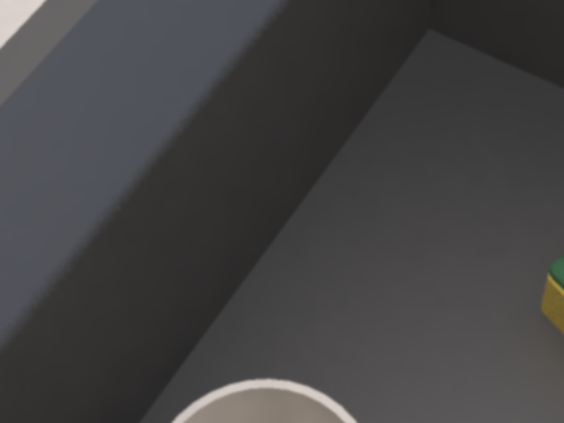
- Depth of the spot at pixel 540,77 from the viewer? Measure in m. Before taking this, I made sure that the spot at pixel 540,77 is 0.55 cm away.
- It looks closer to 0.55 metres, so I'd double-check that 0.55 cm.
